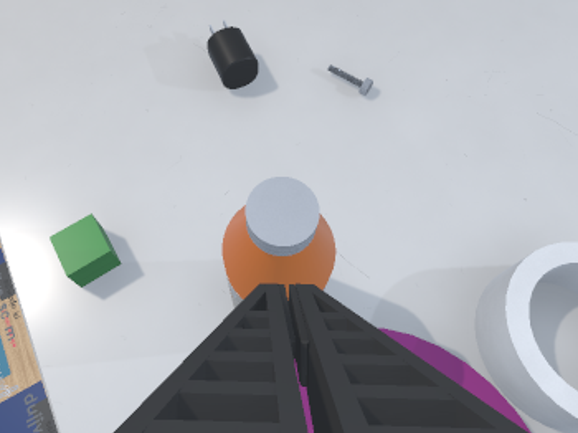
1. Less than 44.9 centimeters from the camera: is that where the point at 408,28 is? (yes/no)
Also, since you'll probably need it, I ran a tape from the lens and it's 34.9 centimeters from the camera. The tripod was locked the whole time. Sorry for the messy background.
yes
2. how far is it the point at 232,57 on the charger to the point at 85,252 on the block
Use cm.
14.3
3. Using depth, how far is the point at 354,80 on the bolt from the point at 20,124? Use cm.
22
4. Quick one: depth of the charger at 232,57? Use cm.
29.8
